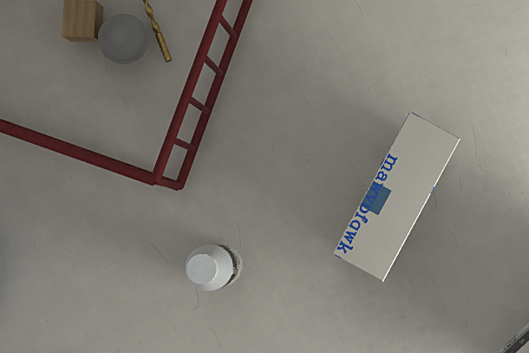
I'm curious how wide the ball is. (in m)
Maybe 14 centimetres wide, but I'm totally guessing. 0.05 m
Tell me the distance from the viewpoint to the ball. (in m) 1.33 m
